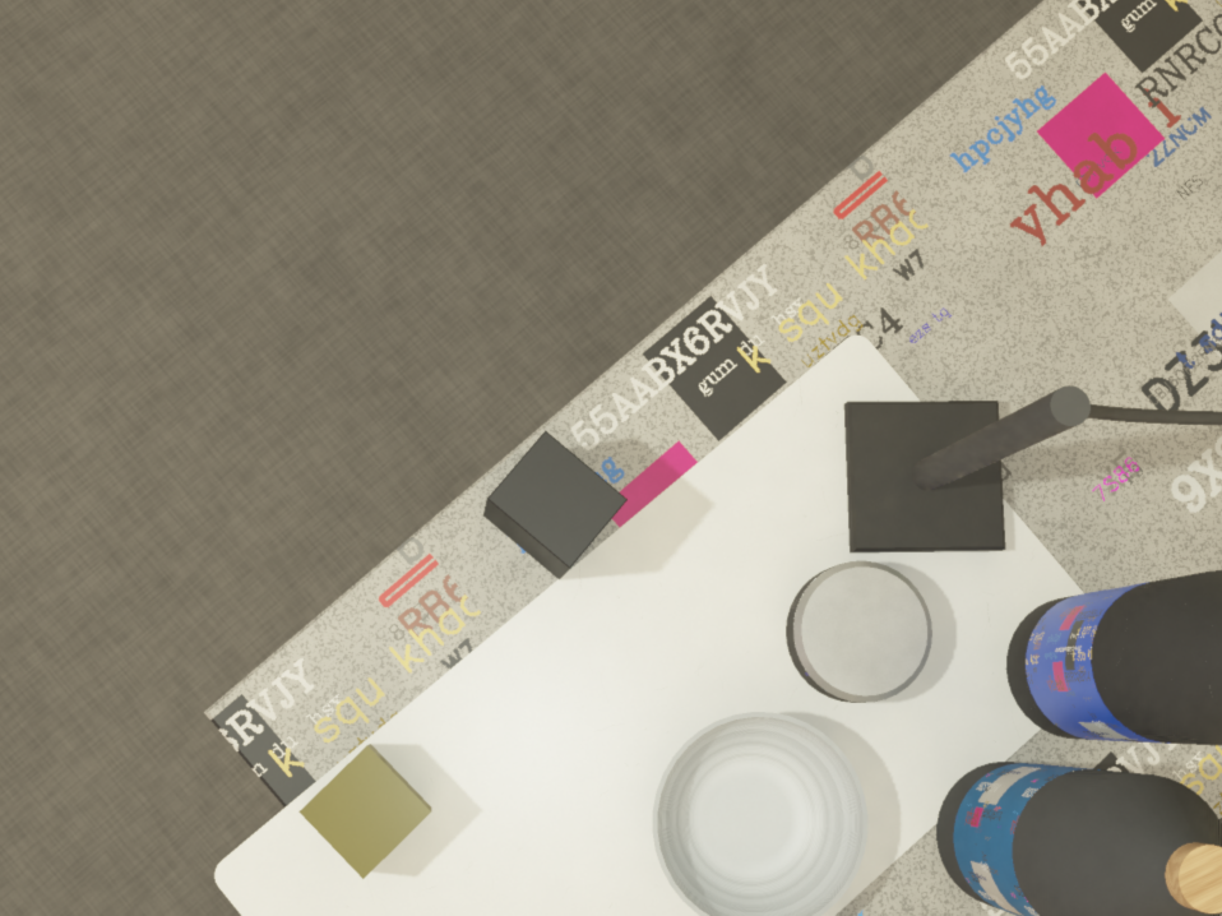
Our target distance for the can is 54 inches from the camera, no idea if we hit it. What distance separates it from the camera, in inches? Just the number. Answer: 44.3
